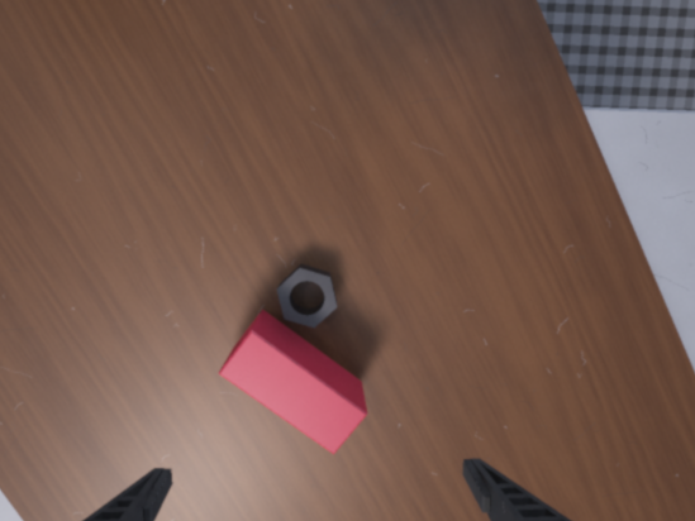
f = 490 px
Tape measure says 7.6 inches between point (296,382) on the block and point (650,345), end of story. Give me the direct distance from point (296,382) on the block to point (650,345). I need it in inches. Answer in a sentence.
Between point (296,382) on the block and point (650,345), the distance is 7.6 inches.
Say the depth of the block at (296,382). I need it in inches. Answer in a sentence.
Seen from the camera, the block at (296,382) lies at a depth of 8.6 inches.
